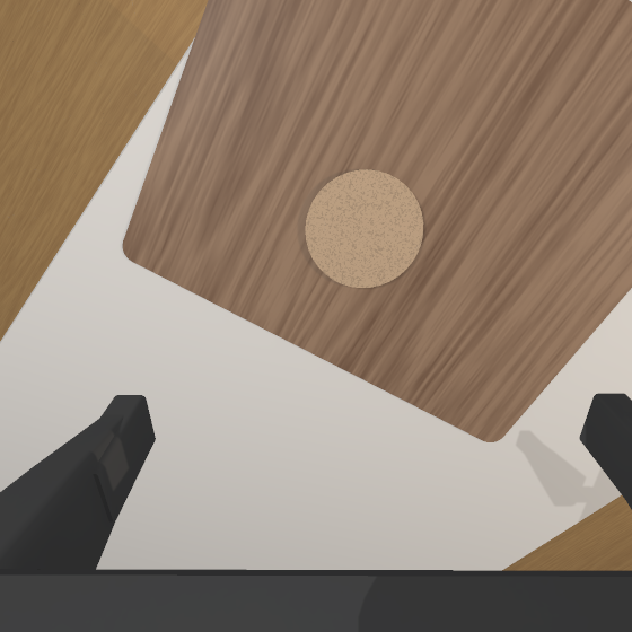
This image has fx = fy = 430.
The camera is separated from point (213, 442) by 0.443 metres.
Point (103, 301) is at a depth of 0.396 metres.
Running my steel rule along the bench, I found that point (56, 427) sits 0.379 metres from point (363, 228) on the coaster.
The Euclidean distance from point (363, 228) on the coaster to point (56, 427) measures 0.379 metres.
